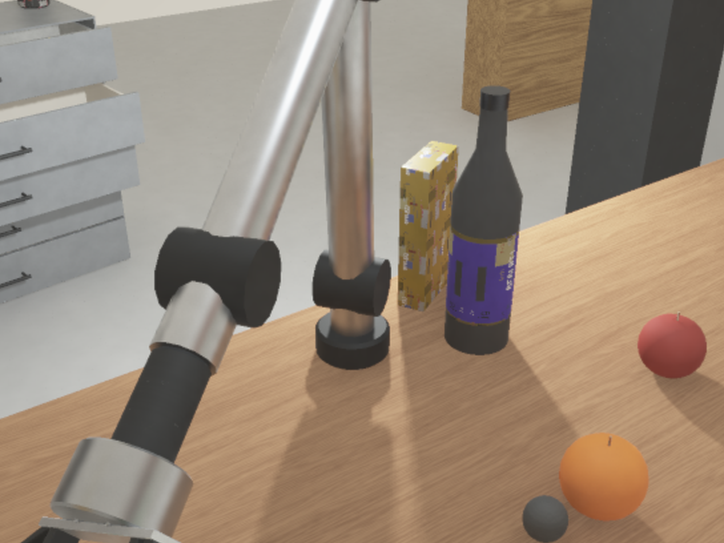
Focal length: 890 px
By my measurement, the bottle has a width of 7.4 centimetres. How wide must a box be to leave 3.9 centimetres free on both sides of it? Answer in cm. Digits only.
15.2

